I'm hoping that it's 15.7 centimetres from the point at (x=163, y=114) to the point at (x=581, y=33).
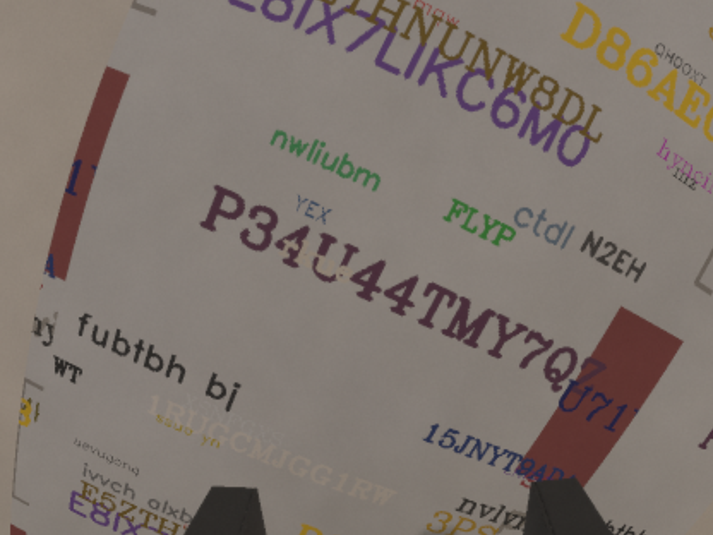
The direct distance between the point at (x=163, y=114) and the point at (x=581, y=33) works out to 9.4 centimetres.
